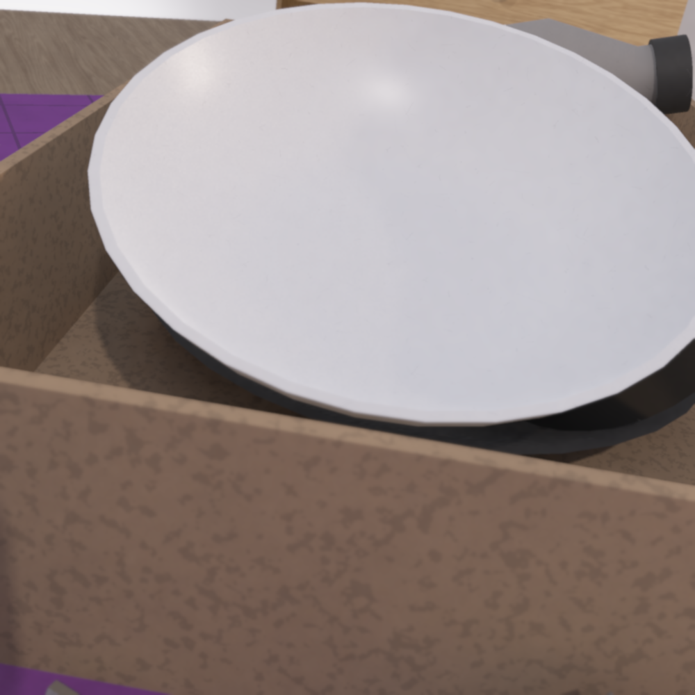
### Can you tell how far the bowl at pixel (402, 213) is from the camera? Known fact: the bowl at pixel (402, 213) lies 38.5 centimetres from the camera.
The bowl at pixel (402, 213) sits 38.5 centimetres from the camera.

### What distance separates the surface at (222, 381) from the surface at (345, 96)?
In the real scene, the surface at (222, 381) and the surface at (345, 96) are separated by 14.9 centimetres, point to point.

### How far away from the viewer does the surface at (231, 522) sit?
The surface at (231, 522) is at a depth of 21.7 centimetres.

